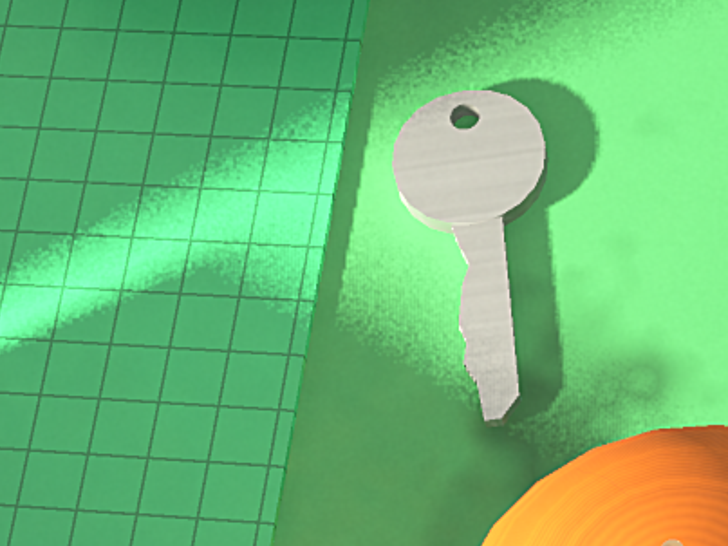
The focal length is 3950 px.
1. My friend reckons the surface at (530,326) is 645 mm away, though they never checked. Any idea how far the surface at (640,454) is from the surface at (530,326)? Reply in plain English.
The distance is about 70 mm.
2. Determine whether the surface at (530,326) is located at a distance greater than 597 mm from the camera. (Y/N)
N
